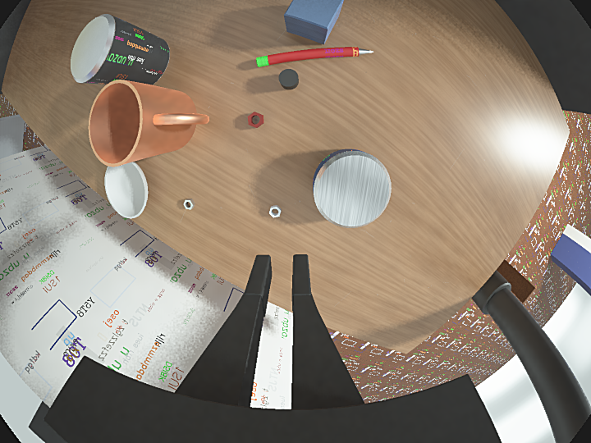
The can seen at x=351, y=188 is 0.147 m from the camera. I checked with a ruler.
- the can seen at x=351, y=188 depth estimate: 0.147 m
